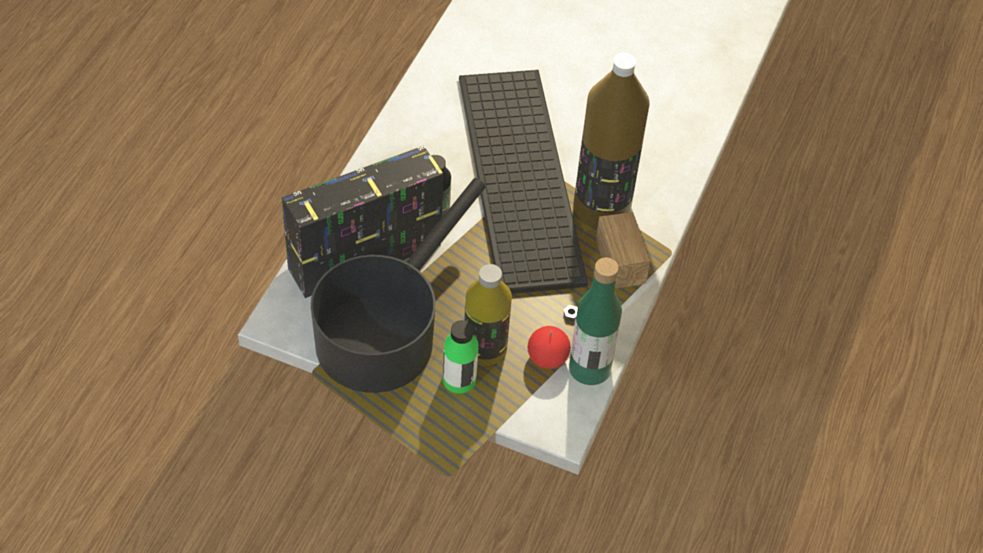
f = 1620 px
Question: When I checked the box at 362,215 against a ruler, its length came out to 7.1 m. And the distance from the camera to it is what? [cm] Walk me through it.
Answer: 7.1 m can't be right, so I'll go by the picture.
Actual size ≈ 23.4 cm
Edge pixels: (286, 250), (442, 192)
Size in the image = √((442 - 286)² + (250 - 192)²) = 166 px
Depth = focal length · actual size / size in the image = 1620 · 23.4 / 166 = 228.4 cm
